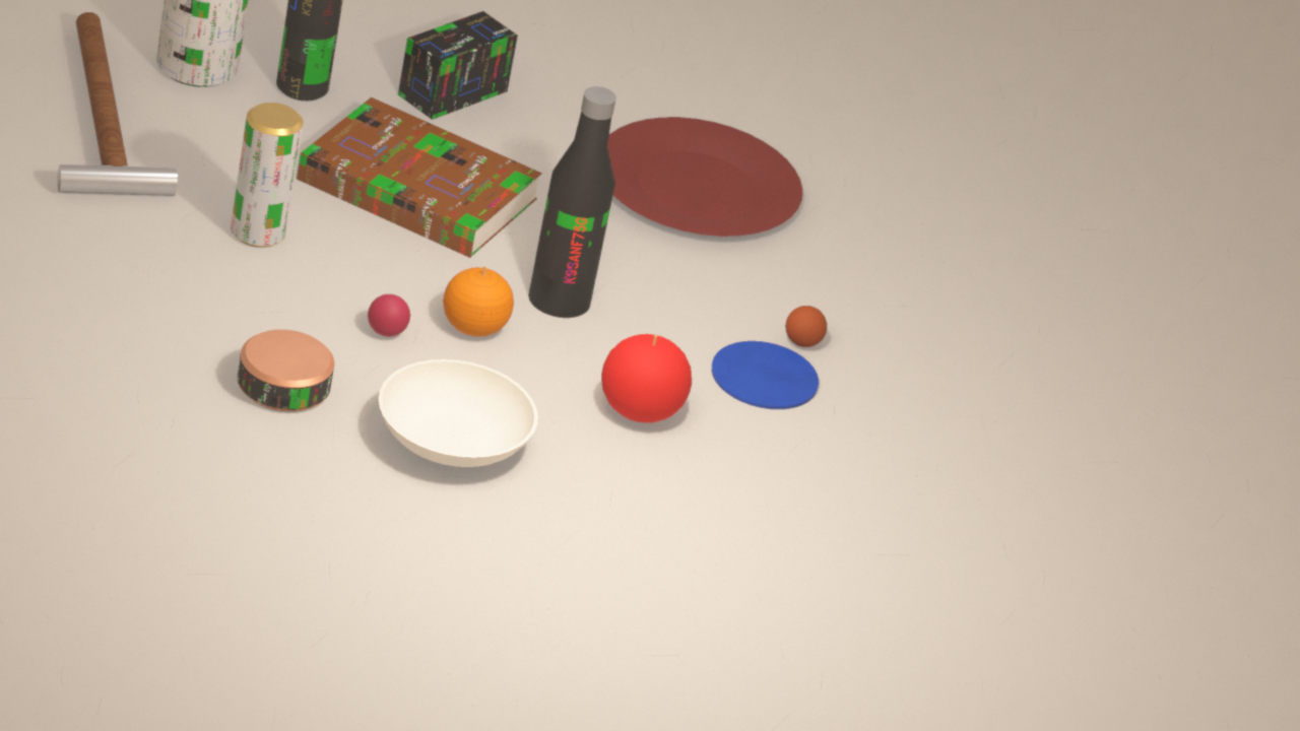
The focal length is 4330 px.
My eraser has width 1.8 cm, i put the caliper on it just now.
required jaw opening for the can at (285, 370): 8 cm
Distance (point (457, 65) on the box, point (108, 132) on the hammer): 37 cm
